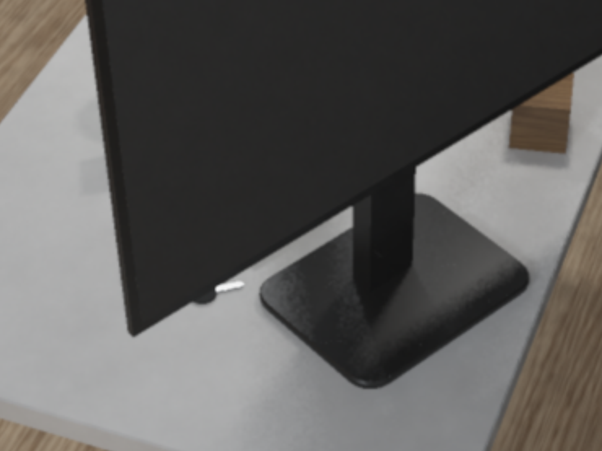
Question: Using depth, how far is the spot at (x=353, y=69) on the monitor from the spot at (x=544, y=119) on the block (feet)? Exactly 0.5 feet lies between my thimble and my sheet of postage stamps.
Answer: roughly 1.3 feet

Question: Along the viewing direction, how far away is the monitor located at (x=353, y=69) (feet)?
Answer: roughly 4.6 feet

